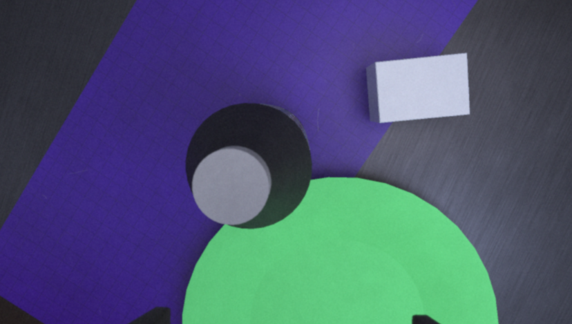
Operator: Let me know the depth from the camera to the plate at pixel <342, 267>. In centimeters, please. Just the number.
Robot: 38.1
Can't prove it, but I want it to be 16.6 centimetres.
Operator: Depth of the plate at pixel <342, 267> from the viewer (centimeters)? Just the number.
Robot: 38.1
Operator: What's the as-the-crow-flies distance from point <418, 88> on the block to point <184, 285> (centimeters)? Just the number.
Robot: 25.2
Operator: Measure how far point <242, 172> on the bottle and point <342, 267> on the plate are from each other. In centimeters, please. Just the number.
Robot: 23.2
